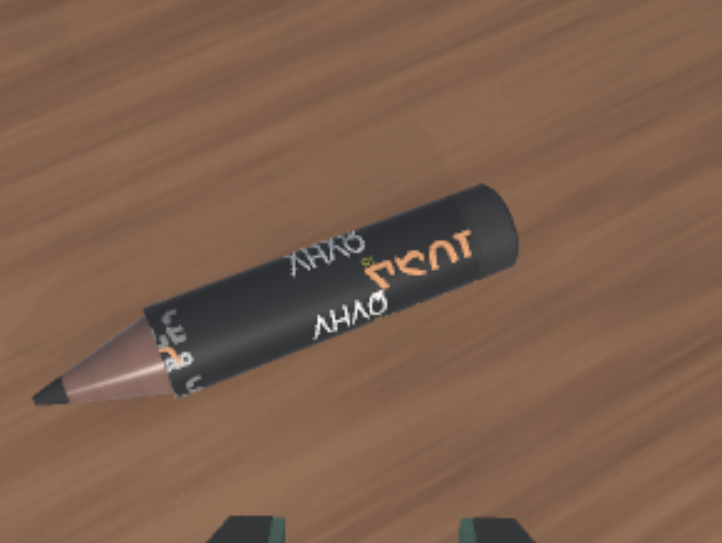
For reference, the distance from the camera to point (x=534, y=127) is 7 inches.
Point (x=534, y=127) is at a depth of 7 inches.
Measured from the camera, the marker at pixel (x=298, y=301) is 6 inches away.
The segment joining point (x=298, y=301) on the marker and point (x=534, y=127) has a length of 2 inches.
